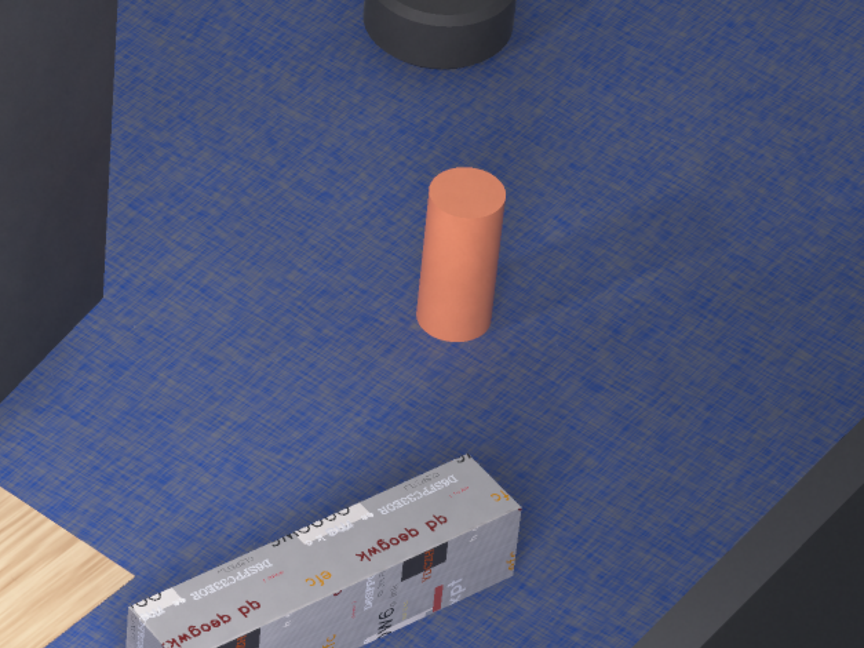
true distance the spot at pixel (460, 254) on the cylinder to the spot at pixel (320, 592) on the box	0.22 m.
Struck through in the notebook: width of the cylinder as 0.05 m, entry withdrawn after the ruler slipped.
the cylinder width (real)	0.03 m.
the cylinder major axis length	0.09 m.
